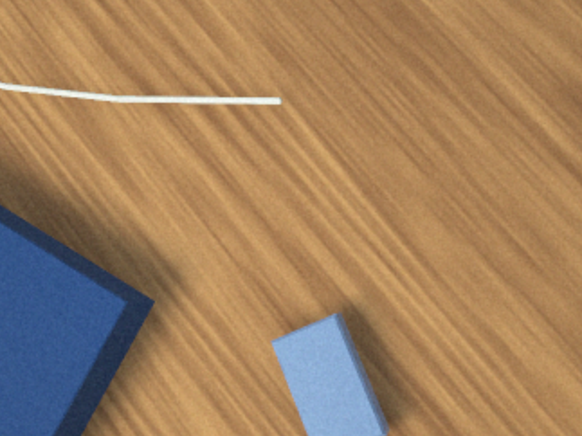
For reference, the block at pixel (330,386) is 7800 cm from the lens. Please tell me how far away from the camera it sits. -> 7800 cm can't be right. It looks like about 33.1 cm.
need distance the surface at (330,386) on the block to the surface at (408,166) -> 11.3 cm
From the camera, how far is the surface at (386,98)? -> 35.9 cm
